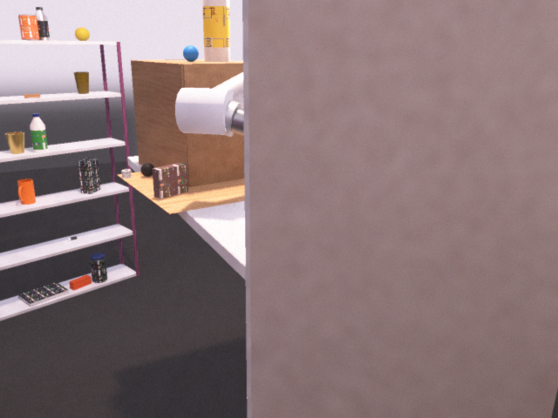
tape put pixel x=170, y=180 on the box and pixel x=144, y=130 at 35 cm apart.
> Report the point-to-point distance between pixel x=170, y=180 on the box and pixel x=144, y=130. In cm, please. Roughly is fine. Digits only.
35
